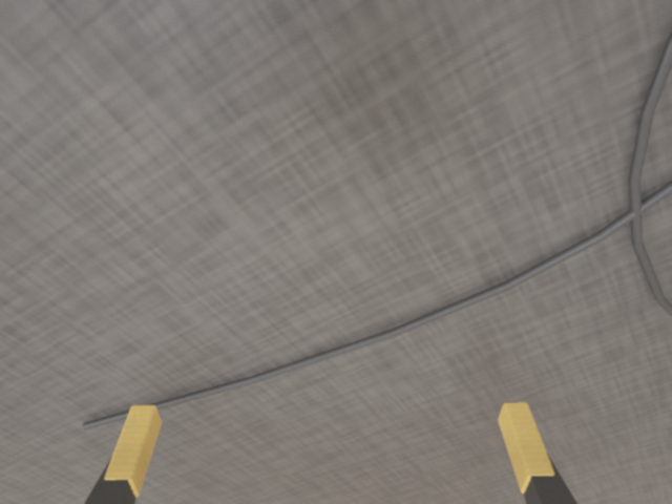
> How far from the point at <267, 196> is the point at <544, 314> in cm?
11.6
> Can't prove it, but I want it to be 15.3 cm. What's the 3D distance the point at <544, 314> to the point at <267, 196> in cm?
11.6
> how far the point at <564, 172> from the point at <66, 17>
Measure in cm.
14.3
